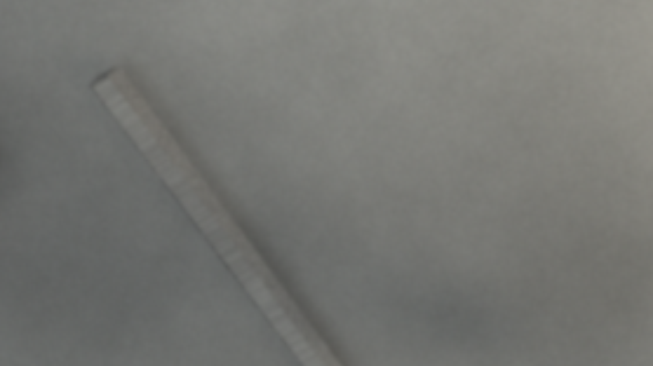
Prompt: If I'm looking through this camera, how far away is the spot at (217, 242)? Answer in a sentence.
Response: The spot at (217, 242) sits 15.5 cm from the camera.

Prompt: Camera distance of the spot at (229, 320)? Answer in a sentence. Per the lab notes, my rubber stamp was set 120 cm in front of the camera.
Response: Measured from the camera, the spot at (229, 320) is 16.6 cm away.

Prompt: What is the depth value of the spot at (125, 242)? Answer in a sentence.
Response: In camera coordinates, the spot at (125, 242) has a depth of 16.1 cm.

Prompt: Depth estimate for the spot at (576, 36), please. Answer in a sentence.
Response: The distance between the lens and the spot at (576, 36) is 14.4 cm.

